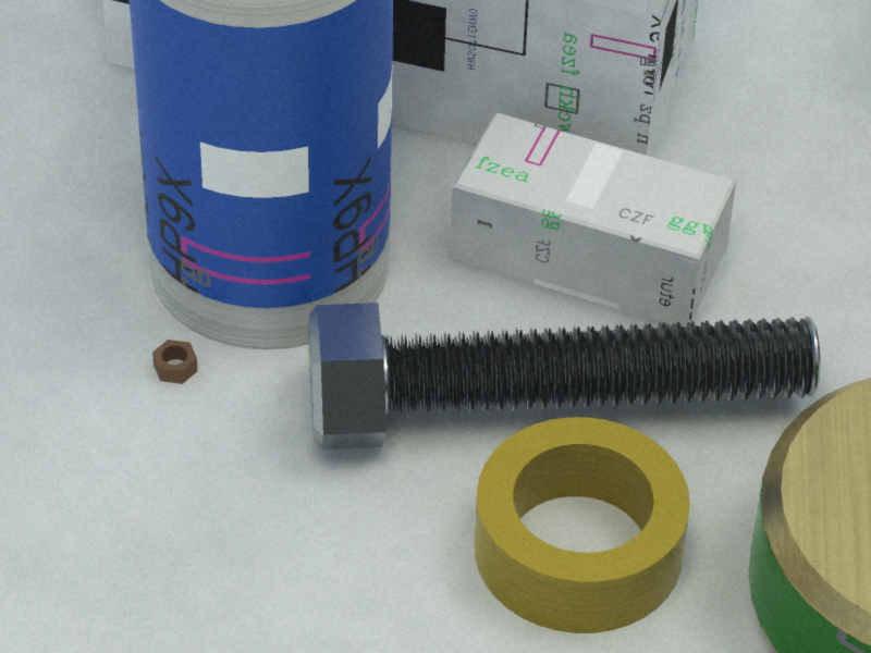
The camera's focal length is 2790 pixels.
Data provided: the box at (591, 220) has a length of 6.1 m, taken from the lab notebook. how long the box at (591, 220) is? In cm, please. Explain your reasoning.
6.1 m can't be right, so I'll go by the picture.
Distance ≈ 69.6 cm
Edges: (455, 182), (723, 258)
Apparent span = √((723 − 455)² + (258 − 182)²) = 279 px
Actual span = distance × apparent span / focal length = 69.6 × 279 / 2790 = 7.0 cm
